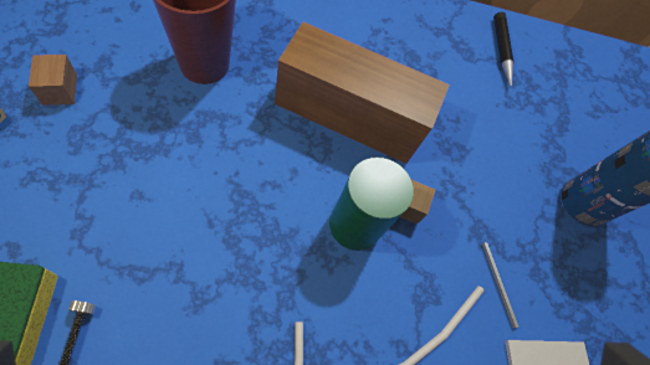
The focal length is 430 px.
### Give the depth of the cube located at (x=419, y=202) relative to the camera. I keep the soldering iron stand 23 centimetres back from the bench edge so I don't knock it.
41.3 centimetres

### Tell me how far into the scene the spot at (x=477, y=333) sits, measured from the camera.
39.8 centimetres

